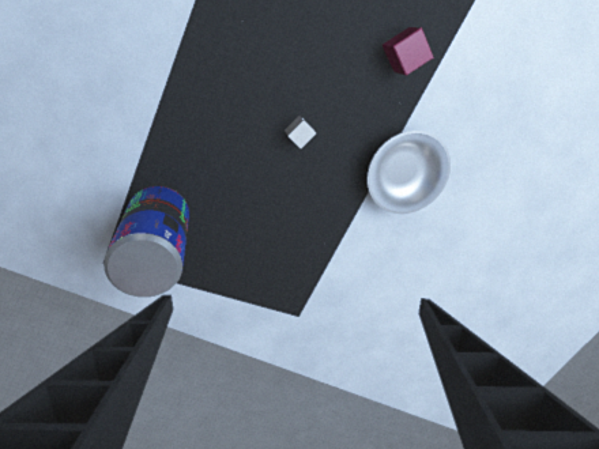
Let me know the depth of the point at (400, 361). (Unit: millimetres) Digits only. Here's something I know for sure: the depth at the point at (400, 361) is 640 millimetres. 640
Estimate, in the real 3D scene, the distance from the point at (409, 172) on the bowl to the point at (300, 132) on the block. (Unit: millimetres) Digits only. 152
